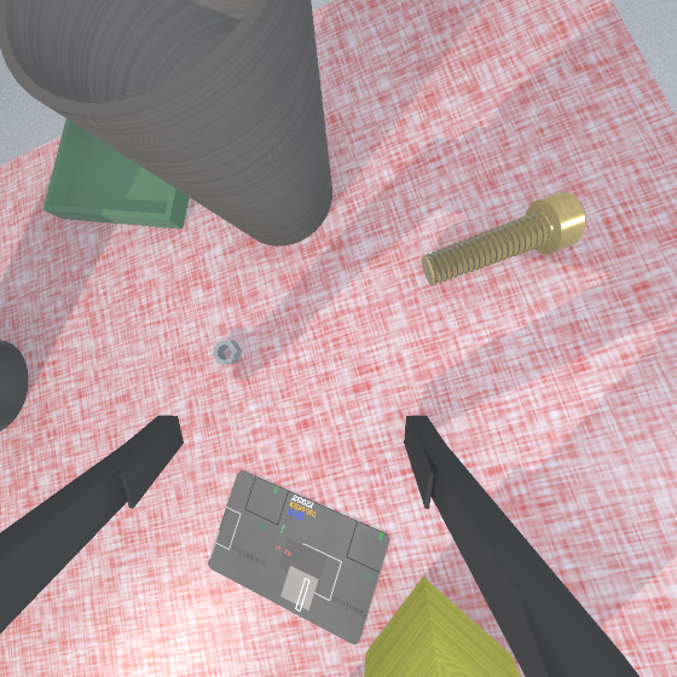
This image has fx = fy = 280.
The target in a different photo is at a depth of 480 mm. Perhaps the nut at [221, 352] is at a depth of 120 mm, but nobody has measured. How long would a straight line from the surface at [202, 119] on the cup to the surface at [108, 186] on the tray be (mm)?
174

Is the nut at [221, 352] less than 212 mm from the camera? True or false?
True

